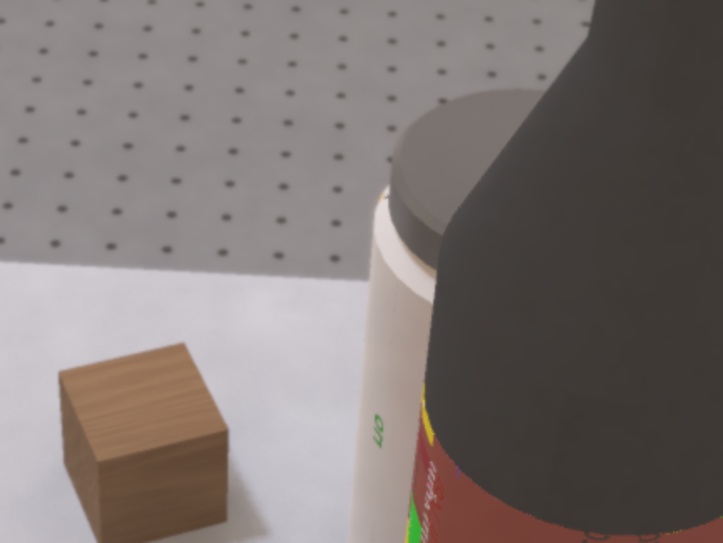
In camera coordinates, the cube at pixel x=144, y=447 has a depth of 55.2 centimeters.
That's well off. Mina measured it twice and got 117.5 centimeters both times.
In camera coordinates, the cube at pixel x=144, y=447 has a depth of 117.5 centimeters.
